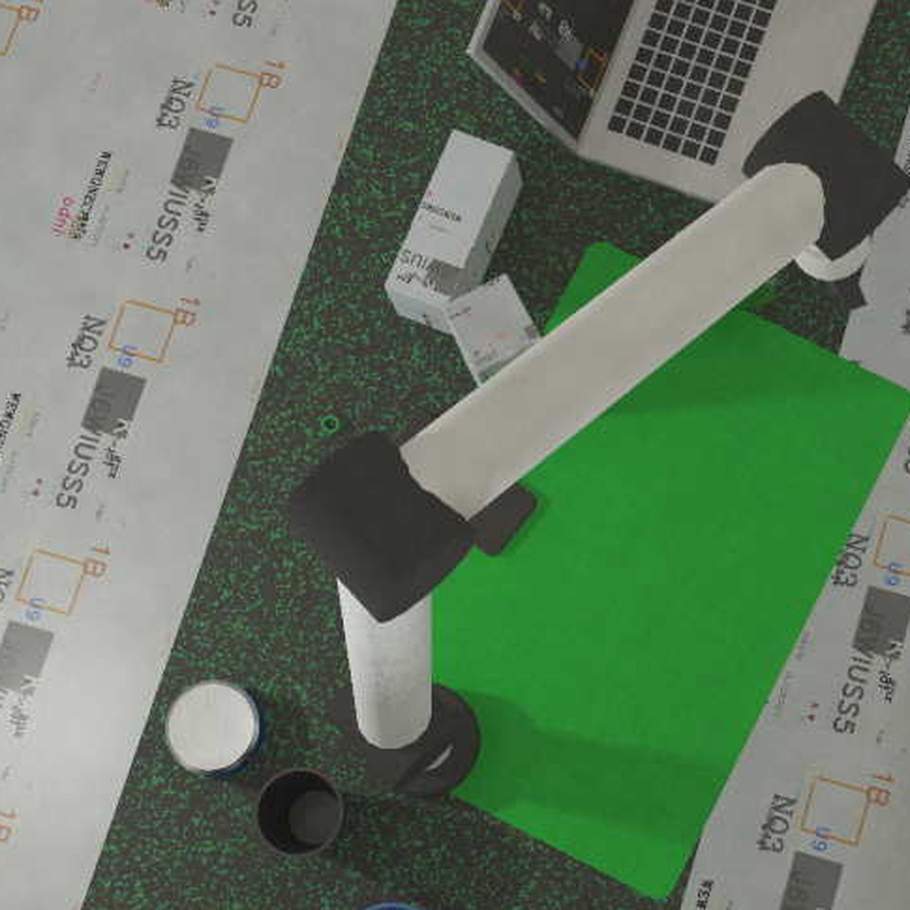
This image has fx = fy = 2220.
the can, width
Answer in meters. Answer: 0.09
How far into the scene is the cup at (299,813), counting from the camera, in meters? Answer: 2.01
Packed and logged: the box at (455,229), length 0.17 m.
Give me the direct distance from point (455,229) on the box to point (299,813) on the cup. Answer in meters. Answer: 0.52
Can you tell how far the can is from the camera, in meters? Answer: 1.9
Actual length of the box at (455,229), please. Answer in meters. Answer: 0.17
